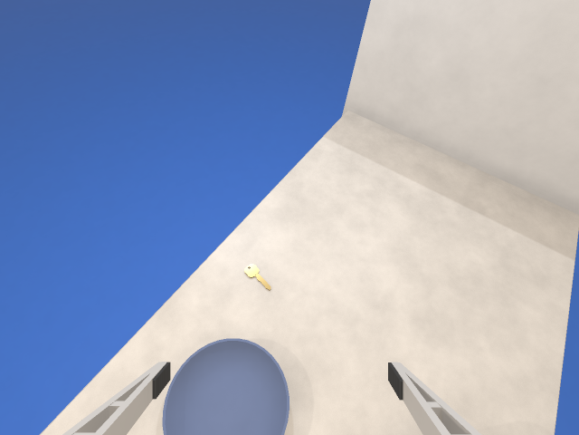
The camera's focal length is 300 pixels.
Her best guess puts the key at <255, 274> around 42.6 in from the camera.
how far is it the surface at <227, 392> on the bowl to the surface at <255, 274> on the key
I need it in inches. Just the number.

6.3

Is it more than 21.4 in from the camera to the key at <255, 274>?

no

